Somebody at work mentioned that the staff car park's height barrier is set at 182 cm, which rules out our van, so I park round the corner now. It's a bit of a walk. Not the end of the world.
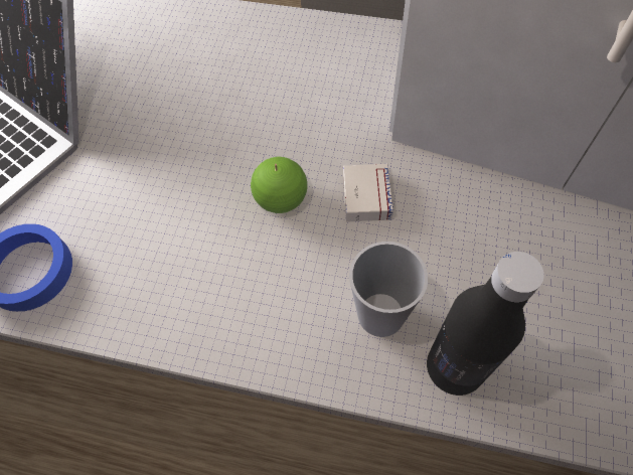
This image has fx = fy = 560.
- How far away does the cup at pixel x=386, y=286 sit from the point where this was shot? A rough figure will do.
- roughly 59 cm
